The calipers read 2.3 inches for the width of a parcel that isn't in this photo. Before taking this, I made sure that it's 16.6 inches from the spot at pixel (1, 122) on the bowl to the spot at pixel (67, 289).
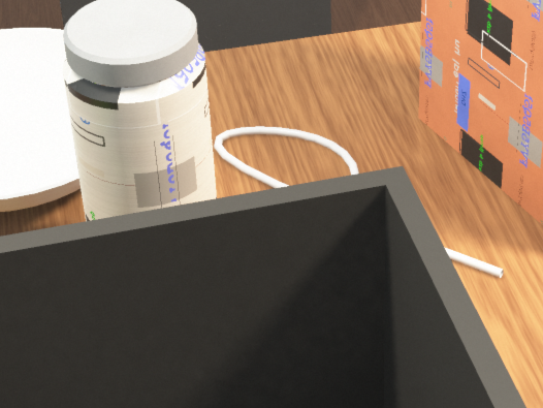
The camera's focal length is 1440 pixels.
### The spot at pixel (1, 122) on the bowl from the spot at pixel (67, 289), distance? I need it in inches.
16.6

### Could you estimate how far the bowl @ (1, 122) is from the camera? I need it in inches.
39.3

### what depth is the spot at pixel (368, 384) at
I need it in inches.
26.6

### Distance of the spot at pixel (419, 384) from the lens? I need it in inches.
23.9

